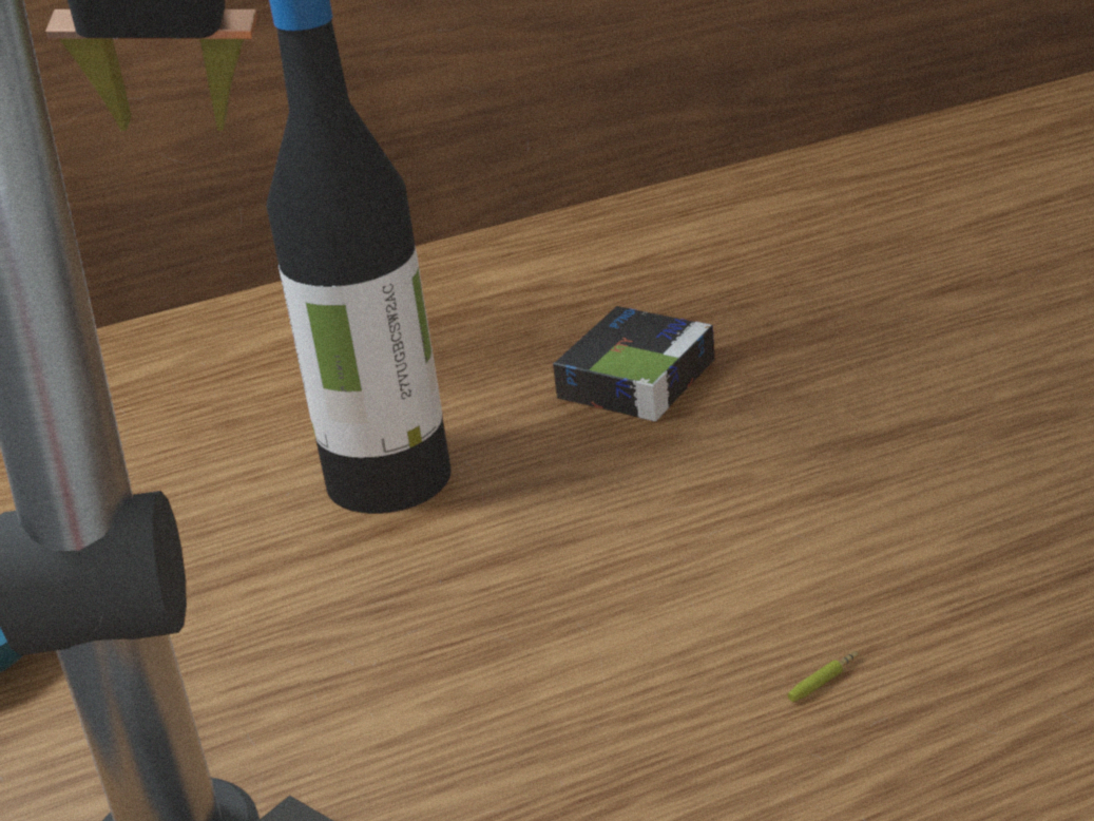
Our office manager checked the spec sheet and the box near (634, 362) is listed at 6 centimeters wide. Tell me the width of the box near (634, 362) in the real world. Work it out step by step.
Actual size ~ 6.0 cm, as given
So the width is 6.0 cm.
